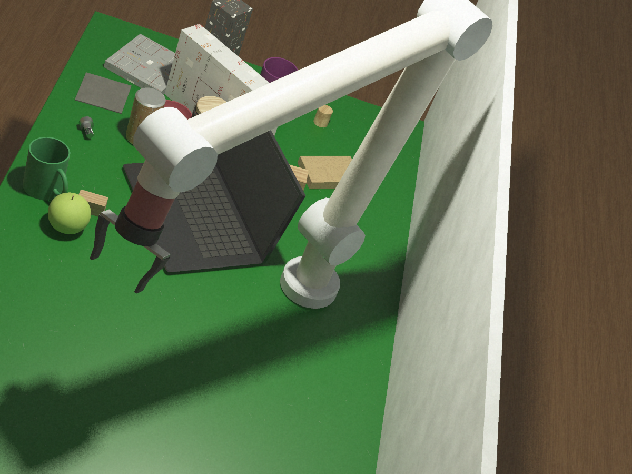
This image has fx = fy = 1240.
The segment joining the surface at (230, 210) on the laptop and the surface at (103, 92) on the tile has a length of 0.44 m.
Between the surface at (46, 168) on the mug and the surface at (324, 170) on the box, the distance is 0.66 m.
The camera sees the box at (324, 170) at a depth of 2.82 m.
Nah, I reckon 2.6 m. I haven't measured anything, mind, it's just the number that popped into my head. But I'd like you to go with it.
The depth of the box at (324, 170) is 2.82 m.
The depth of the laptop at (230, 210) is 2.64 m.
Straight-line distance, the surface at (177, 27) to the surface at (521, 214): 1.35 m.
